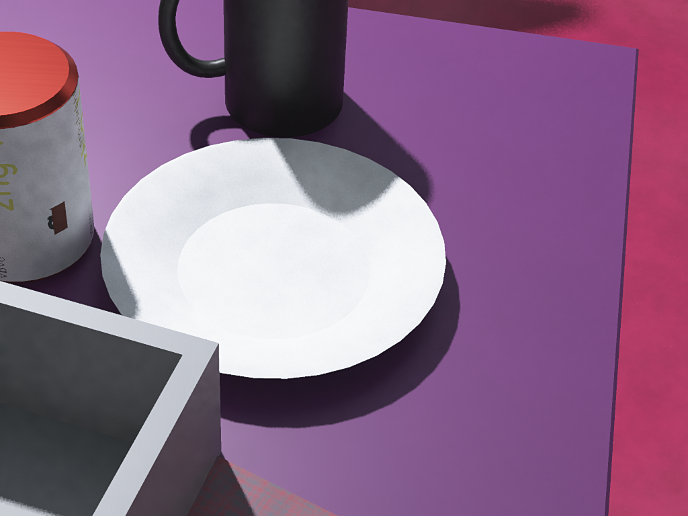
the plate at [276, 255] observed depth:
76.9 centimeters
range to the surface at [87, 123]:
84.6 centimeters
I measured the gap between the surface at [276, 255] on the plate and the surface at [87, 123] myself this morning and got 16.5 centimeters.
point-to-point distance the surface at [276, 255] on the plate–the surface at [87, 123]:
16.5 centimeters
